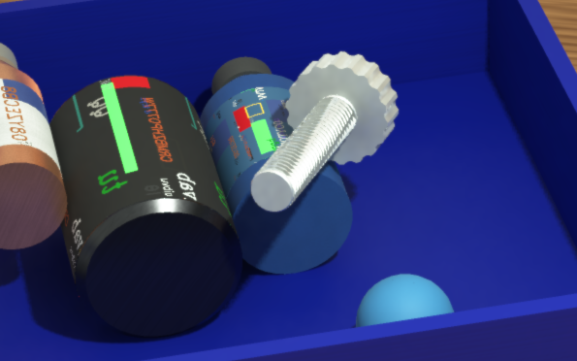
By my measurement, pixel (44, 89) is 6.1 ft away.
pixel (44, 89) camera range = 6.1 ft
